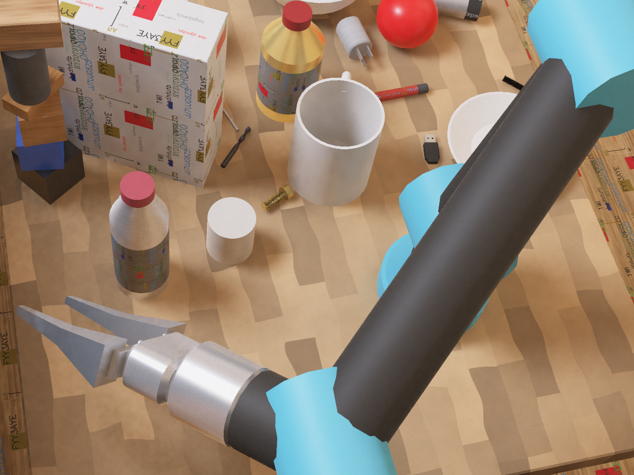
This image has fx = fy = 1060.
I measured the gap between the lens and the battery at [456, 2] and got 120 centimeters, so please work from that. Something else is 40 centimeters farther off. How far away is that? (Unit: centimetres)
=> 160 centimeters
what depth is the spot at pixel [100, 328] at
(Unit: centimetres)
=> around 97.8 centimeters
